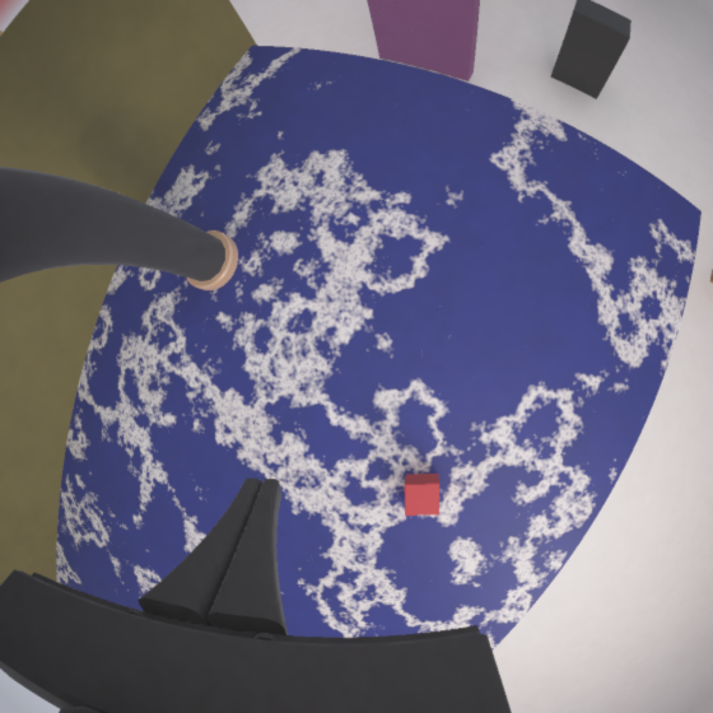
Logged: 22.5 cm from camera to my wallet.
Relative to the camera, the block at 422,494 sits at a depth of 39.6 cm.
